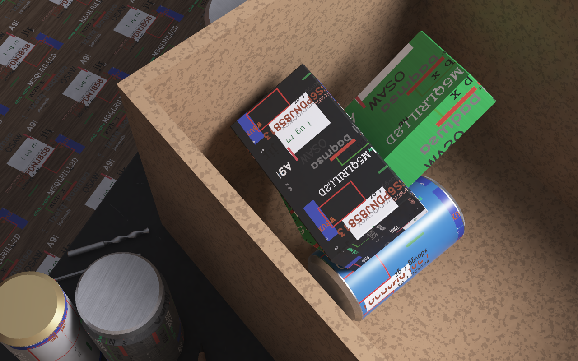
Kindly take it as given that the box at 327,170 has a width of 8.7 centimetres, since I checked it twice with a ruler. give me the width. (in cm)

8.7 centimetres

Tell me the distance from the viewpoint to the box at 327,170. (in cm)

70.1 centimetres

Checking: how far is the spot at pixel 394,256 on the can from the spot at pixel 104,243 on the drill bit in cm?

29.9 centimetres

